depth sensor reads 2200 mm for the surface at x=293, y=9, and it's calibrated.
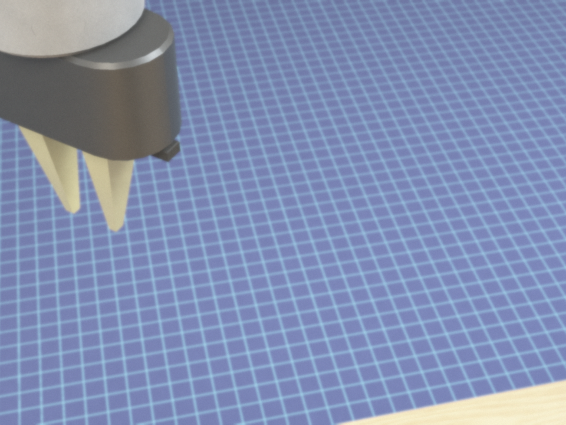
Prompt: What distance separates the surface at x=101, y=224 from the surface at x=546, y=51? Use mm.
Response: Straight line: 1096 mm.

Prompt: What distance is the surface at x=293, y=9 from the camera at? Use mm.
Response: It's 2200 mm, as stated.

